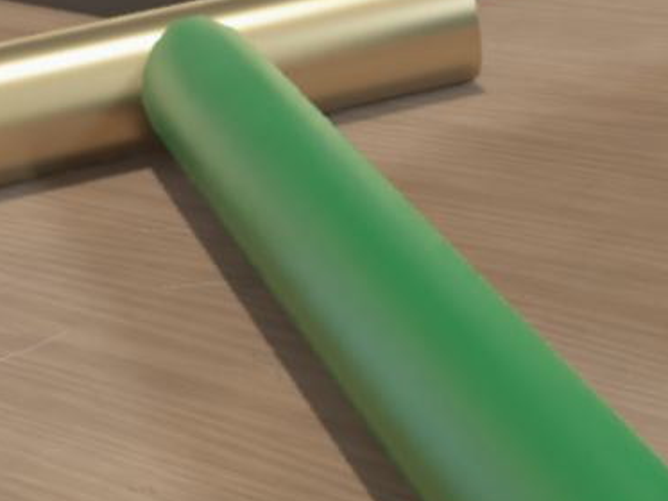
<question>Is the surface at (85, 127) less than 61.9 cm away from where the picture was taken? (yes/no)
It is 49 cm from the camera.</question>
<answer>yes</answer>
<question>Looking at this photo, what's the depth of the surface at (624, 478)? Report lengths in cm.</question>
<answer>The depth is 27.1 cm.</answer>
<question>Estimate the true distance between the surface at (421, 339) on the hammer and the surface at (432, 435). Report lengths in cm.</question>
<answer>Straight line: 2.1 cm.</answer>
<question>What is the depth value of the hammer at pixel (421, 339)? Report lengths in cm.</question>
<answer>The camera is 32.2 cm from the hammer at pixel (421, 339).</answer>
